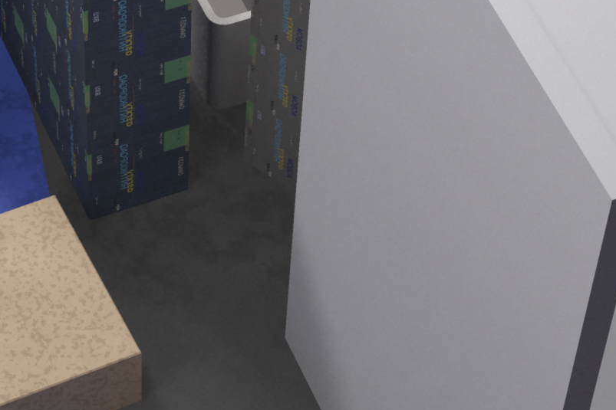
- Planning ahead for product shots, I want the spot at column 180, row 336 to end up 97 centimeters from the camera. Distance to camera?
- 142.6 centimeters
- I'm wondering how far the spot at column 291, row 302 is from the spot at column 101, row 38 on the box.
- 17.8 centimeters
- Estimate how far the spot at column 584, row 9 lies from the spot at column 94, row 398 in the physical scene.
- 47.3 centimeters
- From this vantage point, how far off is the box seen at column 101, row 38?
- 135.3 centimeters
